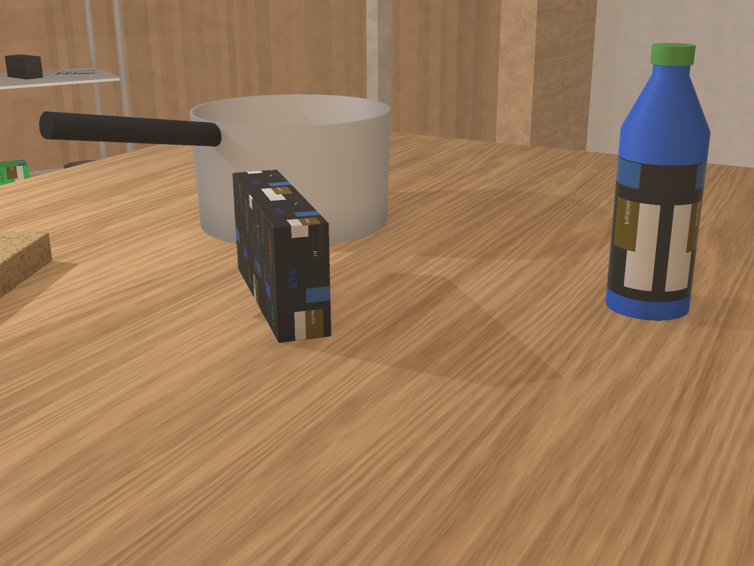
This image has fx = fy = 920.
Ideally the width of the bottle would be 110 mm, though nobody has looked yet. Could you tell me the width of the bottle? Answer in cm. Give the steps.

Distance from the camera: about 67.9 cm
Edges: (616, 176), (703, 186)
Apparent size = sqrt((703 - 616)^2 + (186 - 176)^2) = 88 px
Real size = distance from the camera * apparent size / focal length = 67.9 * 88 / 920 = 6.5 cm
